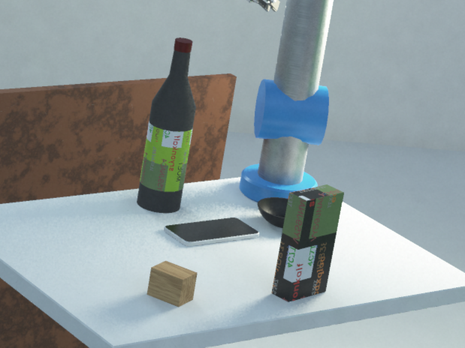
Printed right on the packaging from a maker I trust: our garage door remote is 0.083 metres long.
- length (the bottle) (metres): 0.3
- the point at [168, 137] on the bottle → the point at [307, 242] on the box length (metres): 0.4
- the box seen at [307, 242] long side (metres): 0.2
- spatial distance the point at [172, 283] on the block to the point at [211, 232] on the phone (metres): 0.3
